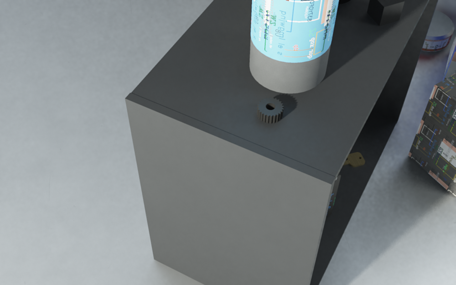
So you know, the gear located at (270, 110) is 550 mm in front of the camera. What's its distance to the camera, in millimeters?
550 mm
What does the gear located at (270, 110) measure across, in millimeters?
Around 23 mm
